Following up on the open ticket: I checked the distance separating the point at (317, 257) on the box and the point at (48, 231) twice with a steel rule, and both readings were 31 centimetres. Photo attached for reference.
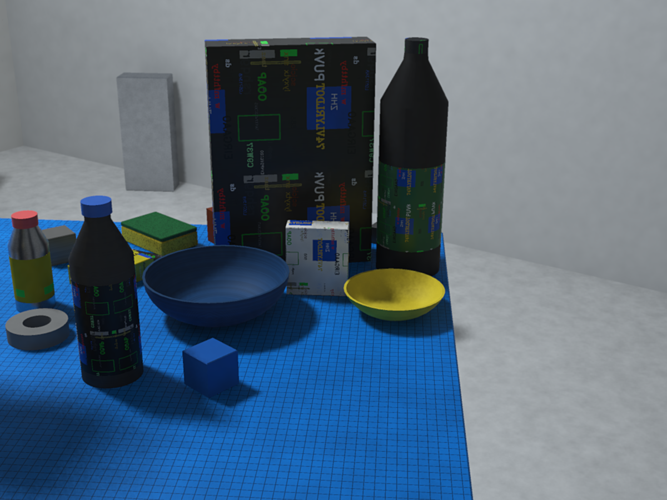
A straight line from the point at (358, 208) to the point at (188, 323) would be 24.1 centimetres long.
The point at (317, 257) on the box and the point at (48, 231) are 31 centimetres apart.
